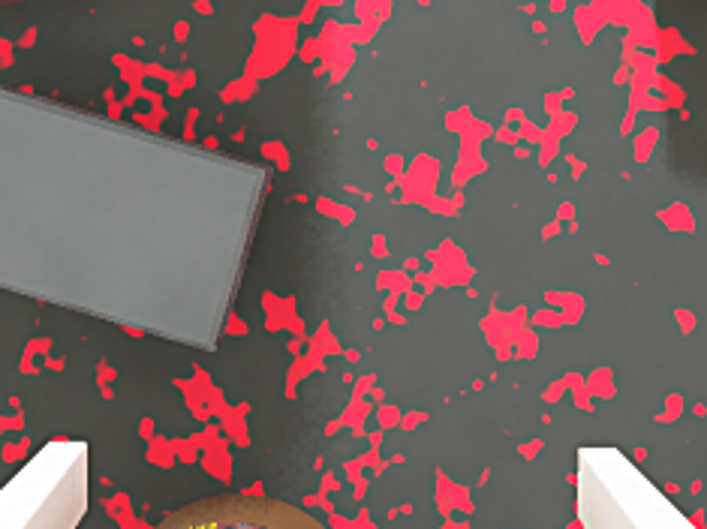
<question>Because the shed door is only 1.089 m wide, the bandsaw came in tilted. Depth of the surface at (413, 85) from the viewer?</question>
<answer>Somewhere near 0.189 m.</answer>
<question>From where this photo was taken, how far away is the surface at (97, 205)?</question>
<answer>The camera is 0.172 m from the surface at (97, 205).</answer>
